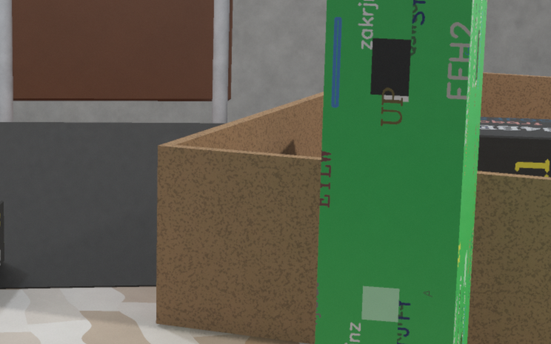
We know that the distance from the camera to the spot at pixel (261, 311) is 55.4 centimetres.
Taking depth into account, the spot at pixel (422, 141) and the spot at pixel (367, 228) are 2.9 centimetres apart.
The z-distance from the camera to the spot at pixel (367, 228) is 38.4 centimetres.
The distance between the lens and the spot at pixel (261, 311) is 55.4 centimetres.
